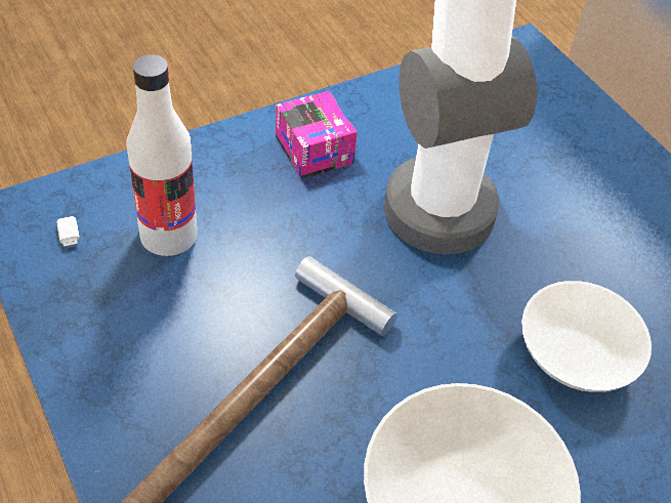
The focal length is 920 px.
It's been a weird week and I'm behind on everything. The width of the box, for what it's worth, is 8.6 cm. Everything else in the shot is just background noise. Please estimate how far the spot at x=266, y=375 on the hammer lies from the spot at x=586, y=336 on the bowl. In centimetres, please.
32.6 cm
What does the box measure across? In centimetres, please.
8.6 cm
